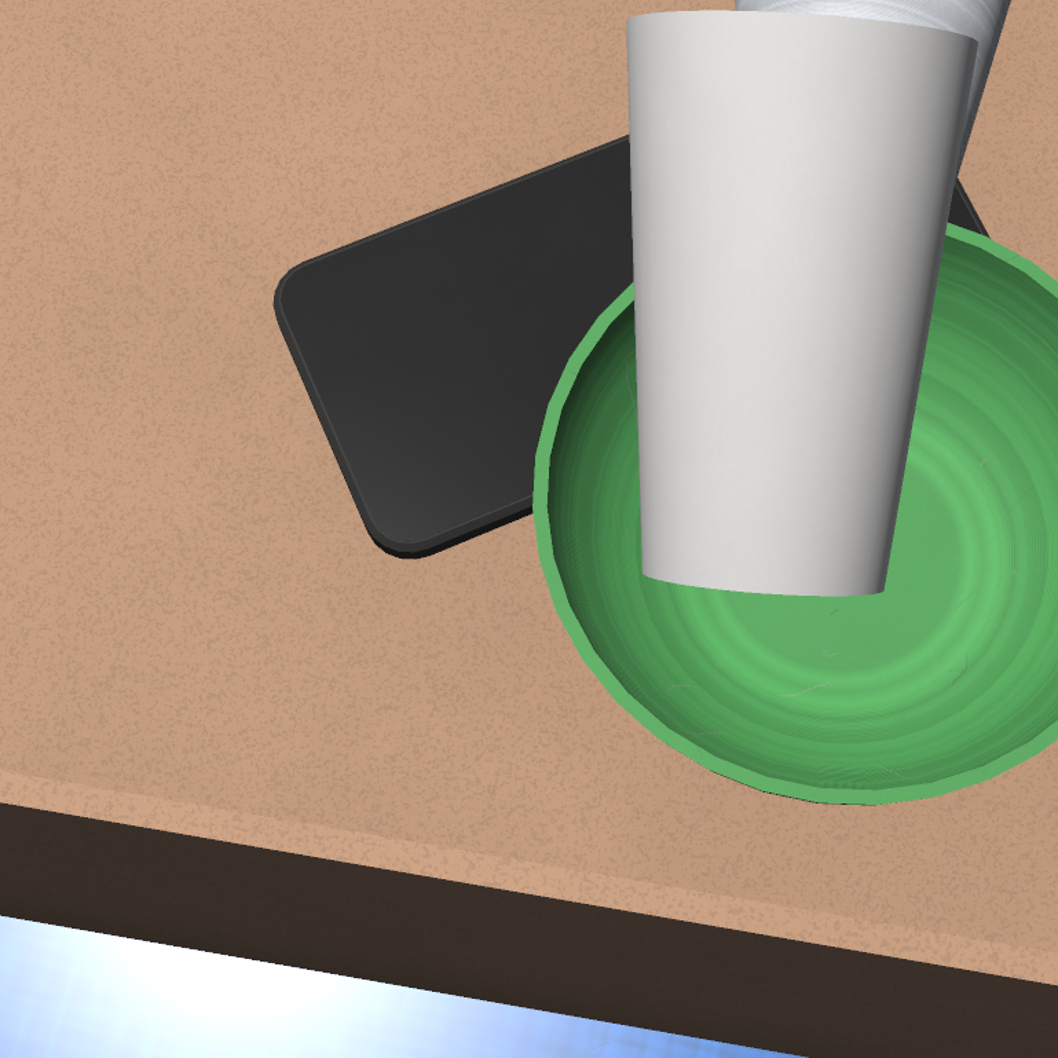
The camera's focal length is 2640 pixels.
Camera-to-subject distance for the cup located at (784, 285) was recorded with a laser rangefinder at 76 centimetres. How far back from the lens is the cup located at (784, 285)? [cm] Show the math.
Distance from the camera ~ 76.0 cm (as stated)
No estimate is needed, so the answer is 76.0 cm.
